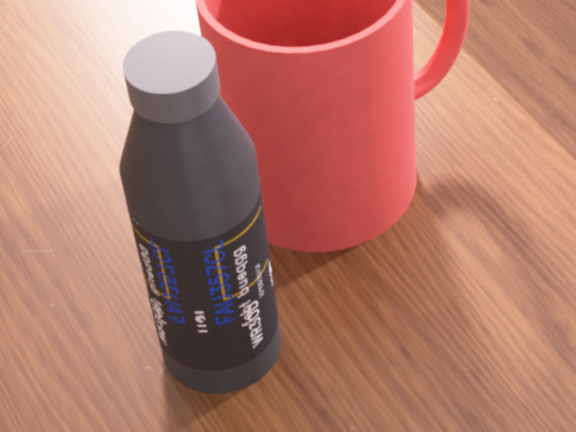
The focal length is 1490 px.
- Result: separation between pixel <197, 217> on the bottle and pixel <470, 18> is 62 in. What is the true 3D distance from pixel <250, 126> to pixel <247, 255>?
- Roughly 3.3 in.
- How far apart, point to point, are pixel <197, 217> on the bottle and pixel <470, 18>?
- 62 in.
